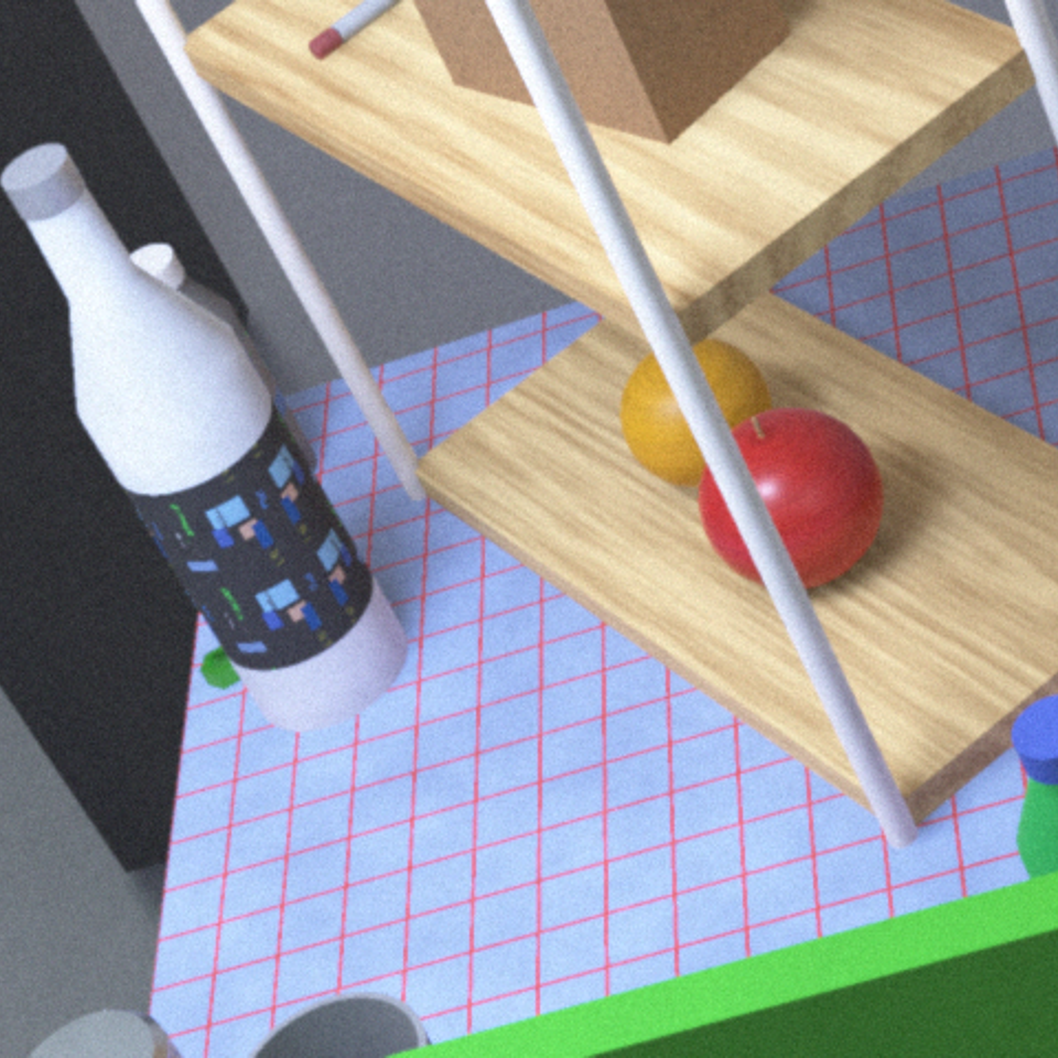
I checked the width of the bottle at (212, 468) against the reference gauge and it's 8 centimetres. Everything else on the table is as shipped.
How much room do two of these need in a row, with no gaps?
16 centimetres
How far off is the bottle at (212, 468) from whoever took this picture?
roughly 163 centimetres
